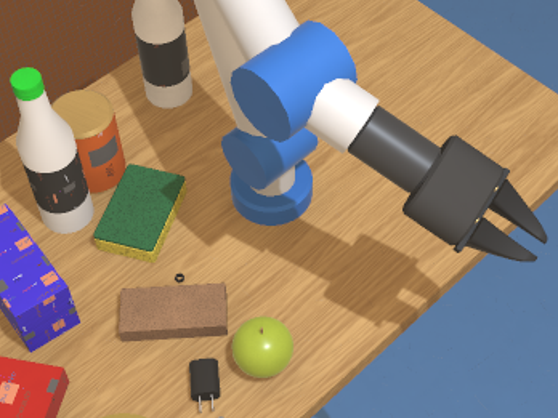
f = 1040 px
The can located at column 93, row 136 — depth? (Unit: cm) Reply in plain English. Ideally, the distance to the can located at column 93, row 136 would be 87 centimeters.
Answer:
The can located at column 93, row 136 sits about 118.6 centimetres away.
